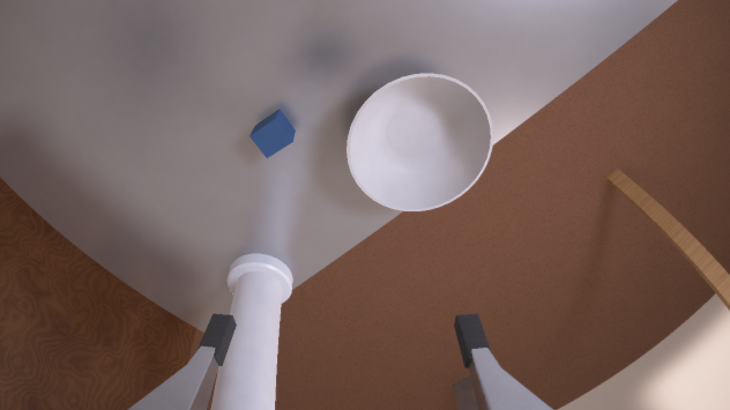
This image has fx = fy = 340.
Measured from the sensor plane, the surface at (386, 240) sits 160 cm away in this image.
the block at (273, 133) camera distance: 36.8 cm.
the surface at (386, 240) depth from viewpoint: 160 cm.
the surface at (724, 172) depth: 165.9 cm.
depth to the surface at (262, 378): 35 cm.
